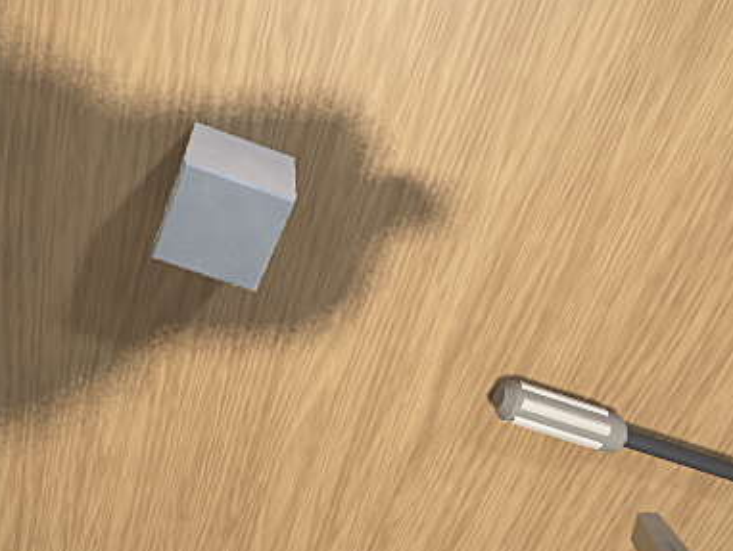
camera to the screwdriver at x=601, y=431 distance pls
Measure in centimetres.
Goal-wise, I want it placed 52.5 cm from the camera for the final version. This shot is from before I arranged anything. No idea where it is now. roughly 28.2 cm
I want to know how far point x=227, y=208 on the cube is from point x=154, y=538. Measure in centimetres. roughly 17.1 cm
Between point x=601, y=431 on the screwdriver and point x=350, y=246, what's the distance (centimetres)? roughly 11.2 cm
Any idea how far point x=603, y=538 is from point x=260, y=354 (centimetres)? roughly 16.8 cm
